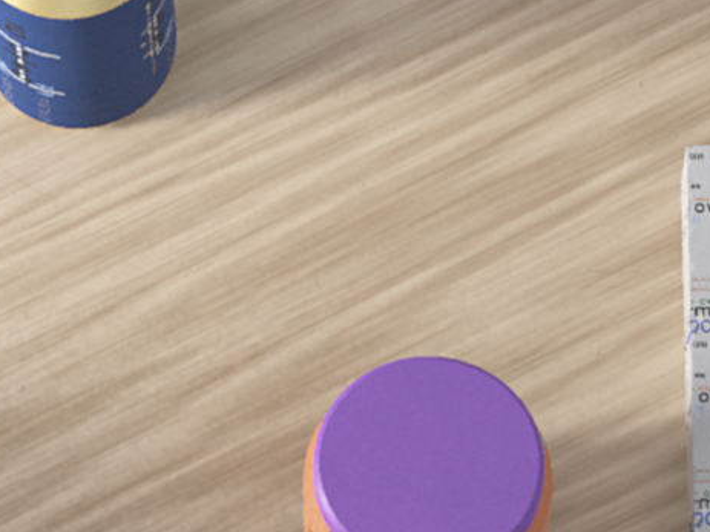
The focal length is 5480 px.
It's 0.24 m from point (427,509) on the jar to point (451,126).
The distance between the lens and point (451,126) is 2.32 m.
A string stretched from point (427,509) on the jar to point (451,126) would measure 0.24 m.
